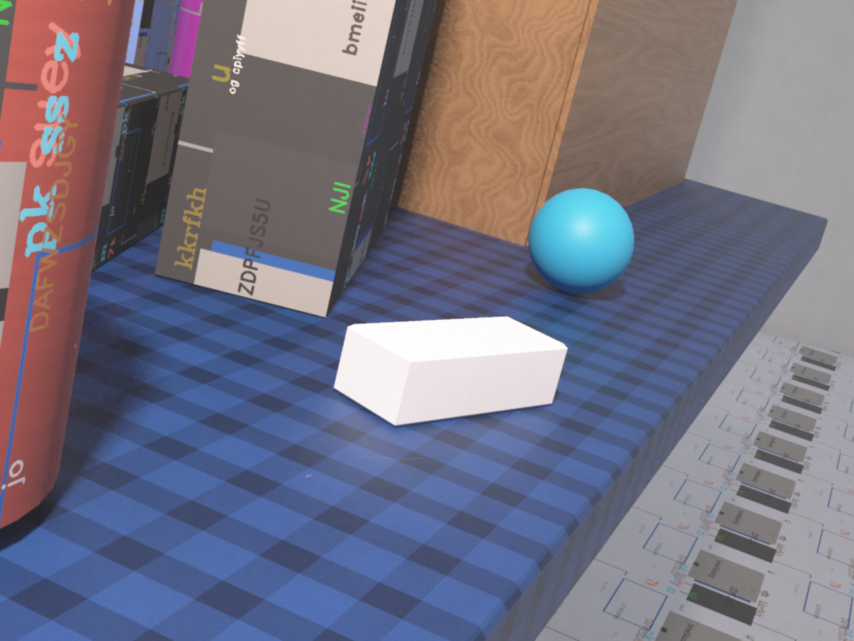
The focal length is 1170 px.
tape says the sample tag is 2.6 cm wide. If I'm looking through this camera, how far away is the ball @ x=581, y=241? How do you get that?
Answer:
Actual size ≈ 4.5 cm
Edges: (543, 278), (618, 203)
Size in the image = √((618 − 543)² + (278 − 203)²) = 106 px
Distance = focal length × actual size / size in the image = 1170 × 4.5 / 106 = 49.7 cm
